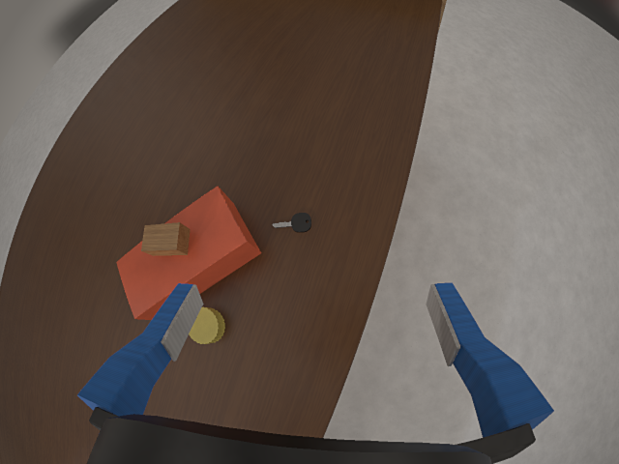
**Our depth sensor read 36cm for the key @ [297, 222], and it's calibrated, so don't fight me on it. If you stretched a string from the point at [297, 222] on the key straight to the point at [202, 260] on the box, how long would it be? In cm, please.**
I get 13.1cm.

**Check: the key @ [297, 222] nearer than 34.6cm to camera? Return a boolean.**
False

